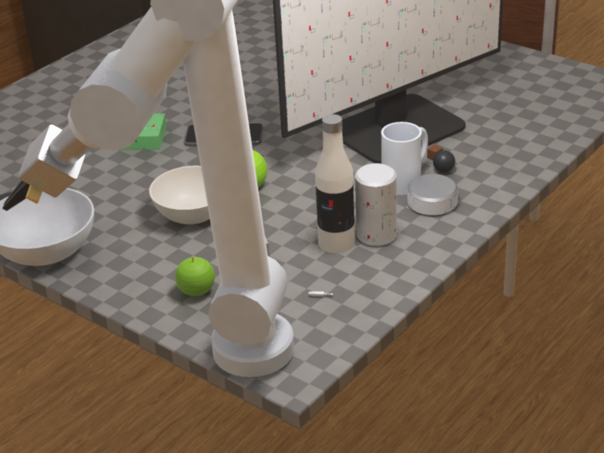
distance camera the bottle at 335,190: 6.1 ft
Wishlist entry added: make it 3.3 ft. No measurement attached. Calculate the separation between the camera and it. 6.1 ft
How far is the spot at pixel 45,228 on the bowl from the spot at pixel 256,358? 1.7 ft
